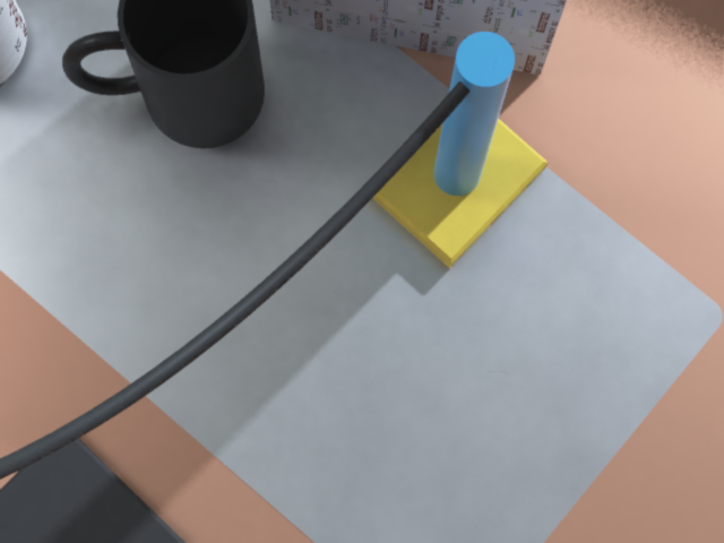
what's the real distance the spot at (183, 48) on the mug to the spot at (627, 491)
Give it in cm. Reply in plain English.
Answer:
Straight-line distance, the spot at (183, 48) on the mug to the spot at (627, 491): 35.8 centimetres.
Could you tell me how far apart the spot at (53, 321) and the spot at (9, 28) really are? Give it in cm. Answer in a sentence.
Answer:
Between the spot at (53, 321) and the spot at (9, 28), the distance is 16.5 centimetres.
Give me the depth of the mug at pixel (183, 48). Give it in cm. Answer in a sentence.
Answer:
The depth of the mug at pixel (183, 48) is 91.3 centimetres.
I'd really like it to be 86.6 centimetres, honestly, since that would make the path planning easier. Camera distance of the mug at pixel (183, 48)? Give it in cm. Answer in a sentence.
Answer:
The z-distance from the camera to the mug at pixel (183, 48) is 91.3 centimetres.
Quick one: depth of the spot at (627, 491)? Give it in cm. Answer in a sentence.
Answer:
Seen from the camera, the spot at (627, 491) lies at a depth of 86.2 centimetres.
